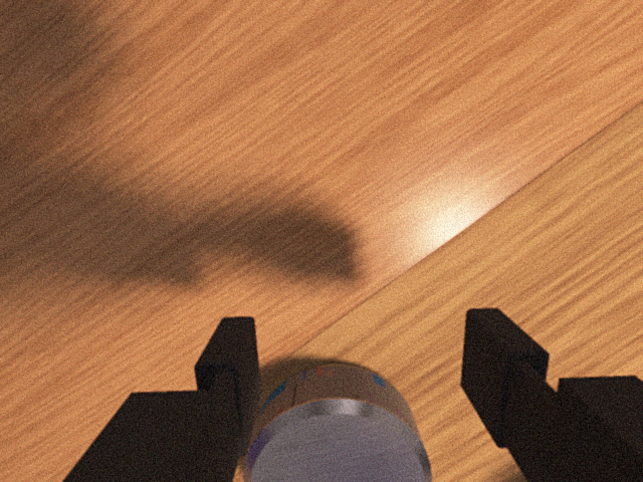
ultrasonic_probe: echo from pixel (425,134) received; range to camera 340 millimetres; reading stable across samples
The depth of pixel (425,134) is 340 millimetres.
